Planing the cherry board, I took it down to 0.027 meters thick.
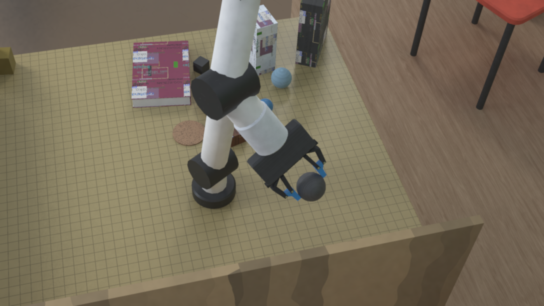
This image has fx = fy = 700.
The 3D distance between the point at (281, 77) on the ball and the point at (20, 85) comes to 0.71 meters.
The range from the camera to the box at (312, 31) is 1.89 meters.
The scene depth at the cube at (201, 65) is 1.92 meters.
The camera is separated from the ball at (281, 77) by 1.88 meters.
